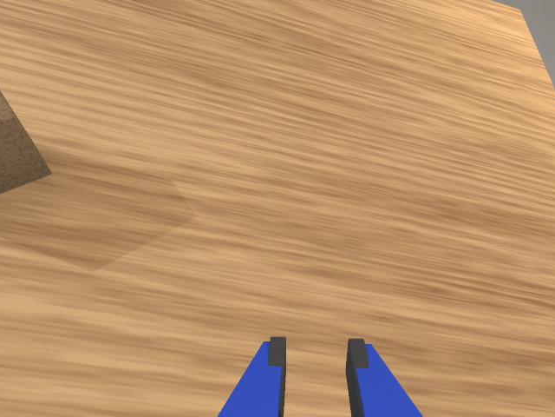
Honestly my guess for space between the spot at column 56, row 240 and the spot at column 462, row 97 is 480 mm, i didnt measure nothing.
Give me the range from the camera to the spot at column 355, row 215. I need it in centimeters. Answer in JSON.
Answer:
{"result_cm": 27.3}
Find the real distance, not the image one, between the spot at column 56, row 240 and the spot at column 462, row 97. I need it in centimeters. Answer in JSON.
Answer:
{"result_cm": 40.9}
